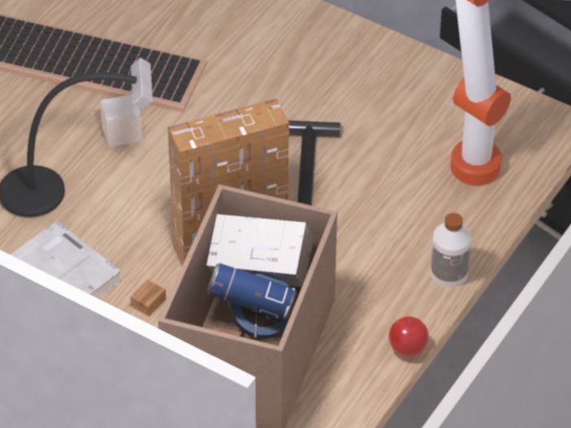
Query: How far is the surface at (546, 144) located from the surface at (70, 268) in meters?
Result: 0.9 m
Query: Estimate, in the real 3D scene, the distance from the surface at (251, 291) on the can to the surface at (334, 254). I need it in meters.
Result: 0.2 m
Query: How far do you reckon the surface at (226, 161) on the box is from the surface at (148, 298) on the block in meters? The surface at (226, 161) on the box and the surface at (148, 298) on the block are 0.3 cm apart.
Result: Roughly 0.3 m. The 0.3 cm figure must have the wrong number or unit.
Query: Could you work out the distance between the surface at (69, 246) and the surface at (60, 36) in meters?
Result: 0.5 m
